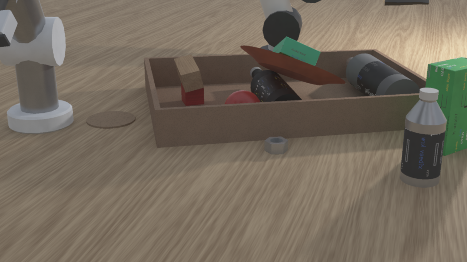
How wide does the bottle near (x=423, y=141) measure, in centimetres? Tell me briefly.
Approximately 6.5 centimeters.
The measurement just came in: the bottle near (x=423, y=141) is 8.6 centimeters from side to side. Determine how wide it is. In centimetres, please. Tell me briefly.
8.6 centimeters wide.
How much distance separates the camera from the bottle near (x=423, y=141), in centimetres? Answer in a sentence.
That's 135.4 centimeters.
